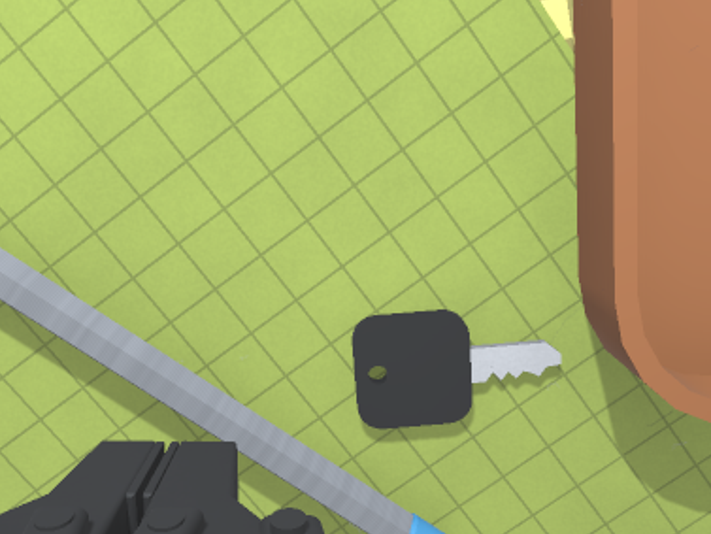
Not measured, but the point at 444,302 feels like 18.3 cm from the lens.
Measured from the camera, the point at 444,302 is 13.9 cm away.
